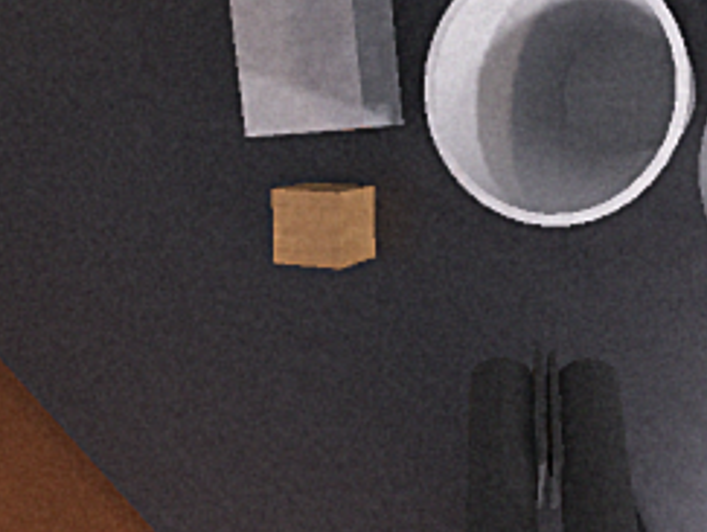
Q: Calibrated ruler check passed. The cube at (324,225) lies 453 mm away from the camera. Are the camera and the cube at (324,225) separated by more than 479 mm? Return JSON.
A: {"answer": false}
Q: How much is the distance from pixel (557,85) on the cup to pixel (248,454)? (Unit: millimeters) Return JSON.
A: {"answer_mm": 285}
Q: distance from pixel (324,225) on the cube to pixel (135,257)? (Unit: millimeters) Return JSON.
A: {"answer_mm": 157}
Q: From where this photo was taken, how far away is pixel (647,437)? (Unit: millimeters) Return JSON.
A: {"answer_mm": 431}
